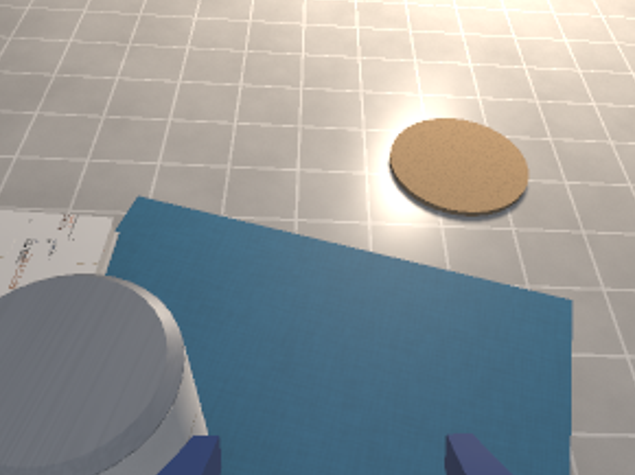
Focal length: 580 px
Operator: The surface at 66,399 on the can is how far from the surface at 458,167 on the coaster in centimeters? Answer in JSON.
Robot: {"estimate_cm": 31.2}
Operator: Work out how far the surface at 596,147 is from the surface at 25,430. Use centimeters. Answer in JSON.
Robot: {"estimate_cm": 41.4}
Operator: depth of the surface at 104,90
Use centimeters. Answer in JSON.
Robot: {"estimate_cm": 44.2}
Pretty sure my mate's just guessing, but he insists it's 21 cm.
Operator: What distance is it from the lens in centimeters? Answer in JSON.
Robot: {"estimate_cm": 44.2}
